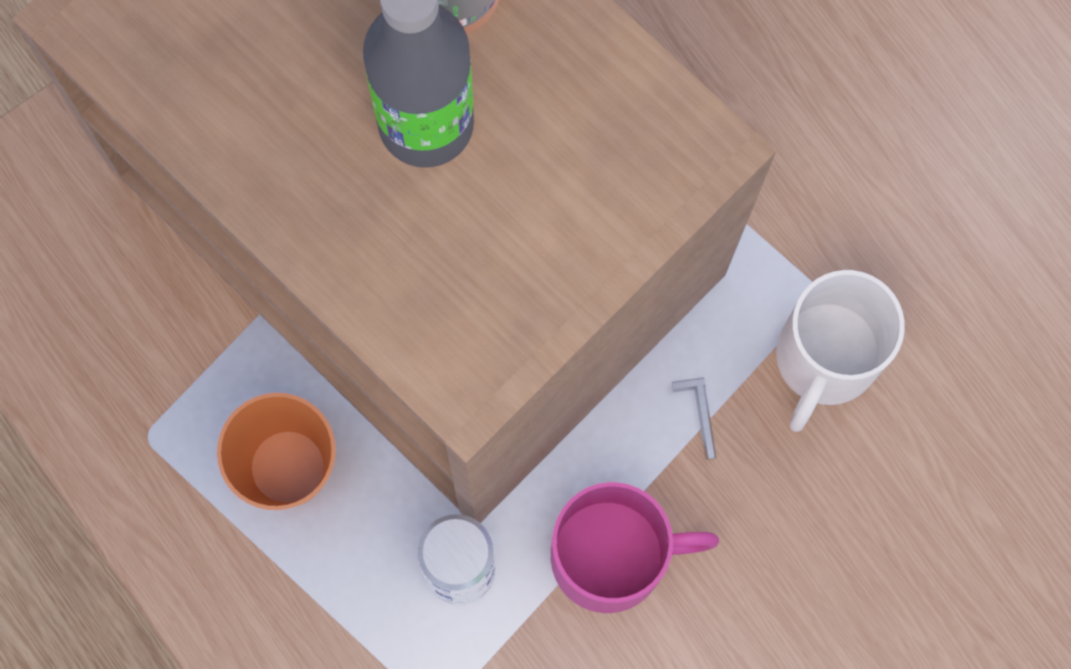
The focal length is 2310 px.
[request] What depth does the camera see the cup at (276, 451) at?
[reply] 1.74 m
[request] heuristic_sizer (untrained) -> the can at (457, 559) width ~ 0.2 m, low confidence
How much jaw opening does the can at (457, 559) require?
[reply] 0.05 m
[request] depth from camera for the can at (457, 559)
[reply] 1.6 m
